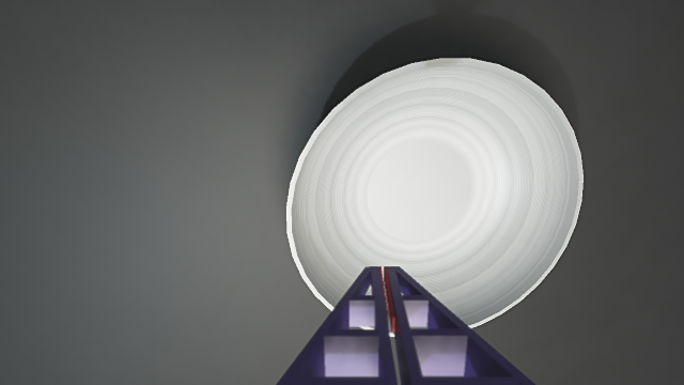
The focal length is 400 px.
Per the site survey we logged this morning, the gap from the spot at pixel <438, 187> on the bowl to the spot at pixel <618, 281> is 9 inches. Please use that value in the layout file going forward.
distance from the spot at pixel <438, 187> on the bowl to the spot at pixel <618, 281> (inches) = 9
